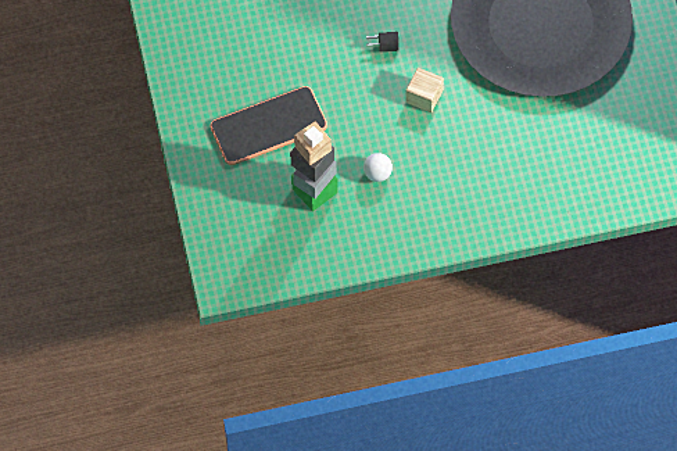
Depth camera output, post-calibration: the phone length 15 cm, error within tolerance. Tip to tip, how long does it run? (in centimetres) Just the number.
15
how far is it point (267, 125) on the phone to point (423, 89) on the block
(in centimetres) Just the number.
22
